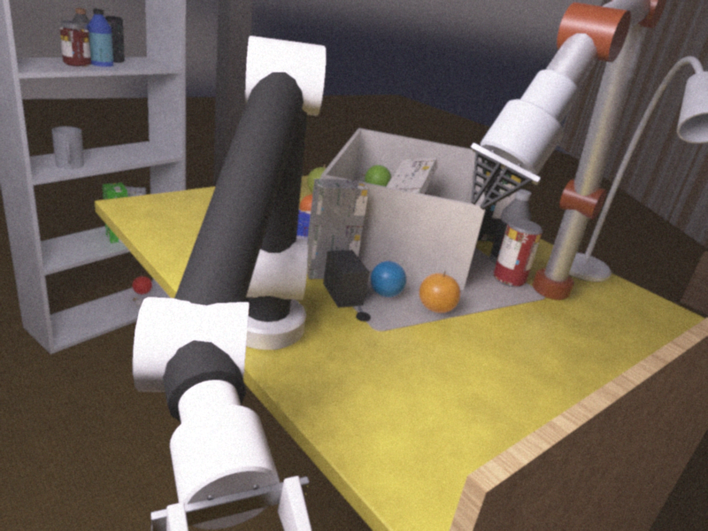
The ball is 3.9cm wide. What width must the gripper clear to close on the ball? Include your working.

True size = 3.9 cm (given)
So the width is 3.9 cm.
